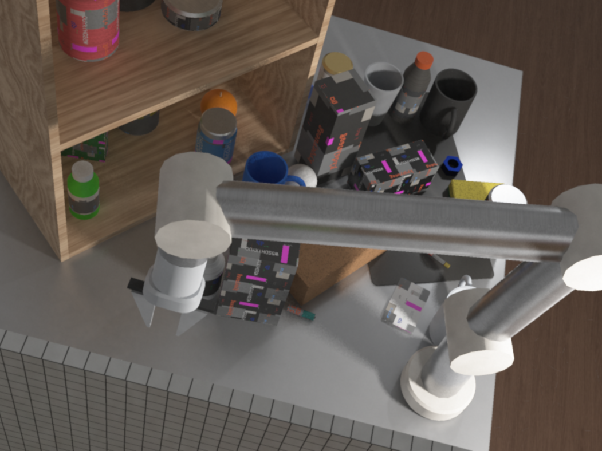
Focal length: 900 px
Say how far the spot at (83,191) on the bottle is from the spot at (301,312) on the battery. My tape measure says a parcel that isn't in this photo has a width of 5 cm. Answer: 37.4 cm
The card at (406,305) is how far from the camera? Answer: 143.2 cm
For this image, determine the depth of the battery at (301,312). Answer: 138.5 cm
